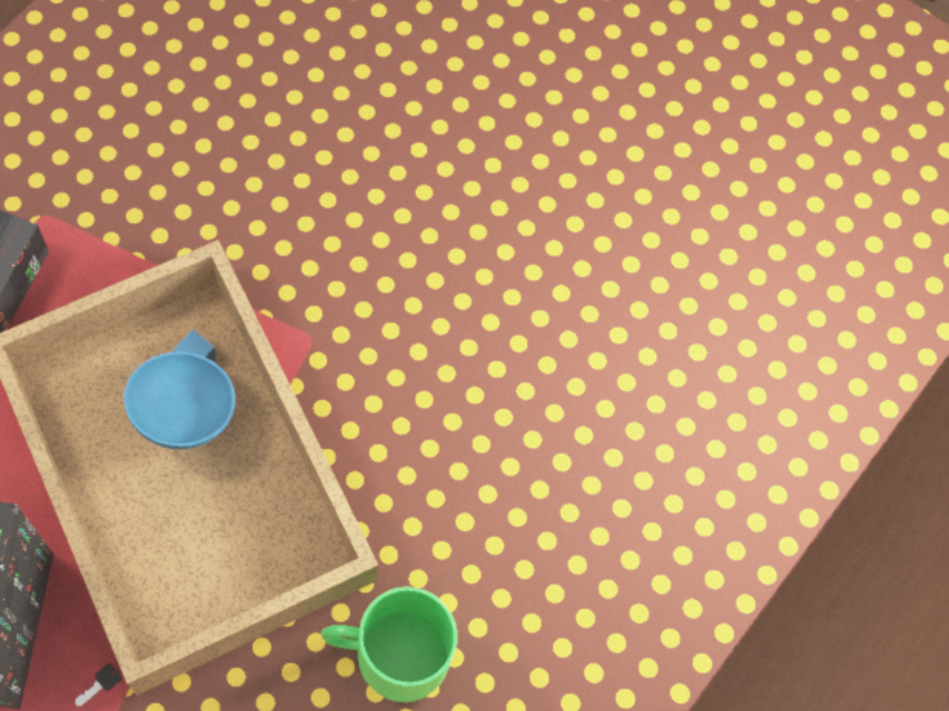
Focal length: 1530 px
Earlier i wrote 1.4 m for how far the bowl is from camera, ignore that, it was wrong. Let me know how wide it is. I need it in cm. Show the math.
Distance from the camera ≈ 155.9 cm
Opposite edges: (125, 400), (234, 400)
Size in pixels = 234 - 125 = 109 px
True size = distance from the camera × size in pixels / focal length = 155.9 × 109 / 1530 = 11.1 cm
